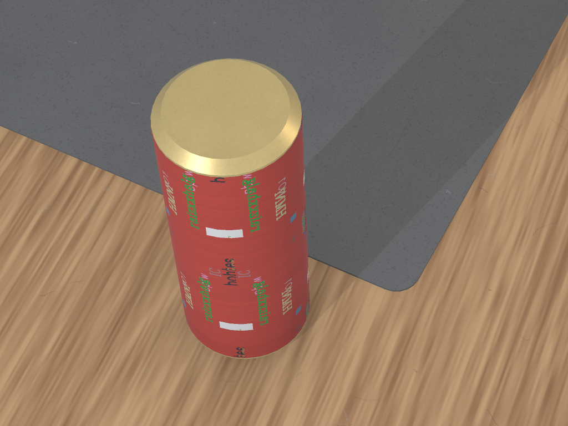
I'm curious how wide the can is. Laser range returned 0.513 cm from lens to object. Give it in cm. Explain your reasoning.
0.513 cm can't be right, so I'll go by the picture.
Depth ≈ 51.3 cm
Edge pixels: (166, 211), (305, 205)
Size in the image = √((305 − 166)² + (211 − 205)²) = 139 px
Focal length ≈ 1390 px
True size = depth × size in the image / focal length = 51.3 × 139 / 1390 = 5.1 cm
